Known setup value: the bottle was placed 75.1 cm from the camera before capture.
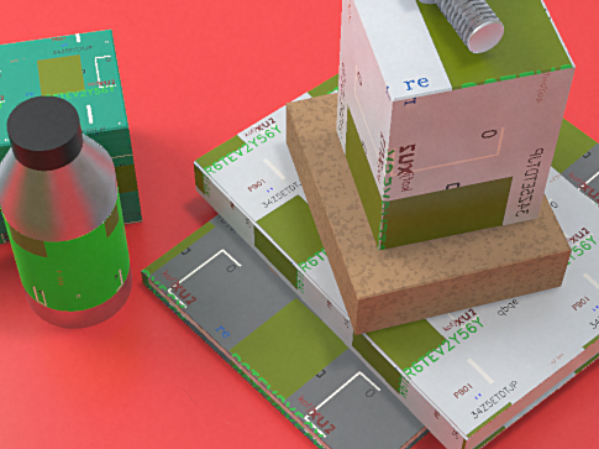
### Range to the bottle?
75.1 cm

